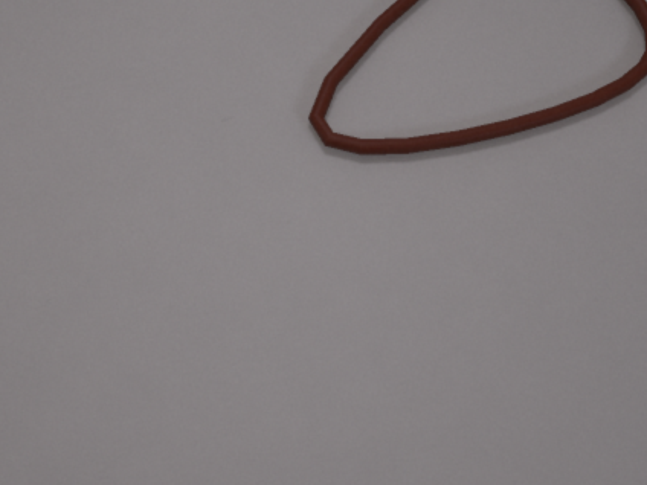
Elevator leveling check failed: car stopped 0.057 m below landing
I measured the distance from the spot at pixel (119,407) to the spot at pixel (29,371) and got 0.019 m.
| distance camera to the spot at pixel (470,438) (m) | 0.15 |
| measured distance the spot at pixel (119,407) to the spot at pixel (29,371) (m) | 0.019 |
